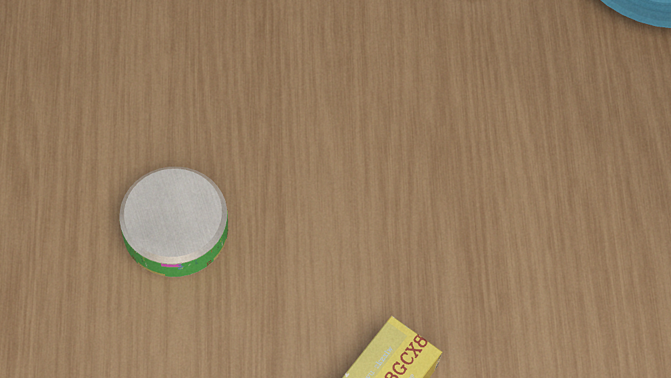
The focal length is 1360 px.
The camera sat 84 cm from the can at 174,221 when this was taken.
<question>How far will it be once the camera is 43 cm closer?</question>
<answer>41 cm</answer>
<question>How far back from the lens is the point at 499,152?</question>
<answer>90.3 cm</answer>
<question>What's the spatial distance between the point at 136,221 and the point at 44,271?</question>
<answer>6.9 cm</answer>
